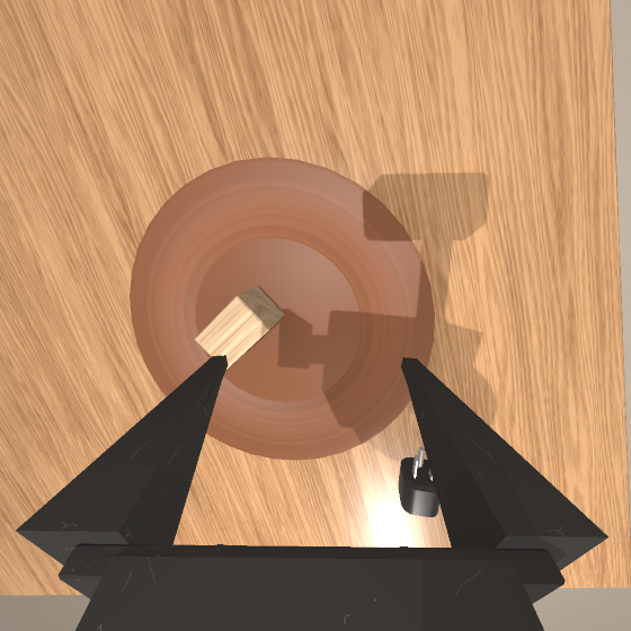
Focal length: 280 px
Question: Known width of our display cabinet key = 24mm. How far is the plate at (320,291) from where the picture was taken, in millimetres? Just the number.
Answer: 211

